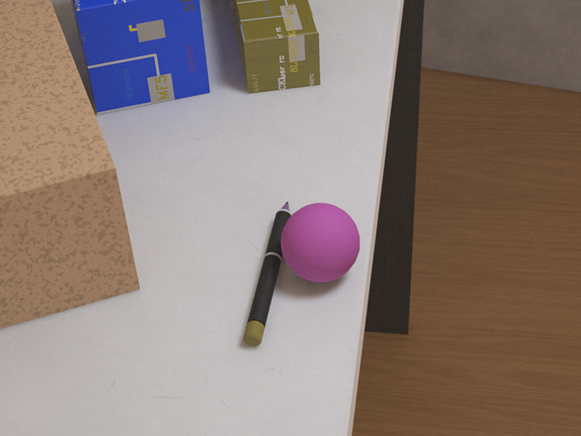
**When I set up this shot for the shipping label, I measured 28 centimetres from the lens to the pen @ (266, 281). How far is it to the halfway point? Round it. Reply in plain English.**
It works out to 14 centimetres.

